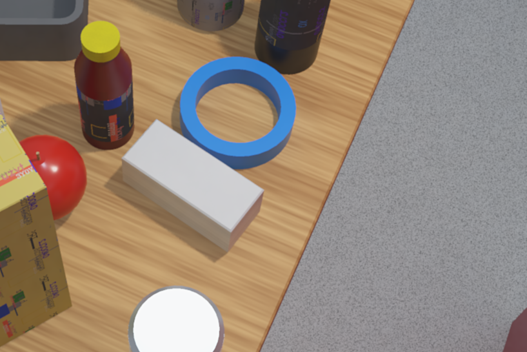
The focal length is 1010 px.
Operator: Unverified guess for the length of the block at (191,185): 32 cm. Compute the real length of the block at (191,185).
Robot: 11.7 cm
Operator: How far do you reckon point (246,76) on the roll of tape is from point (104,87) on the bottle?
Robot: 16.5 cm
